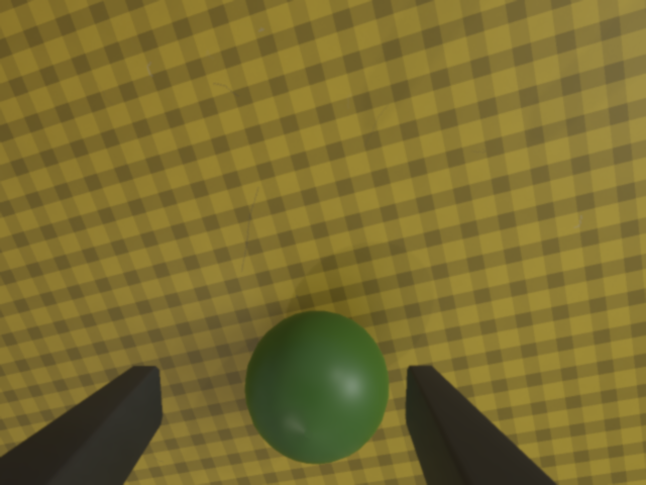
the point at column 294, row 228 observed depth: 20.3 cm
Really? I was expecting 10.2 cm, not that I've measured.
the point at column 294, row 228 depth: 20.3 cm
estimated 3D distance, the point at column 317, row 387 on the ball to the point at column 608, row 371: 16.1 cm
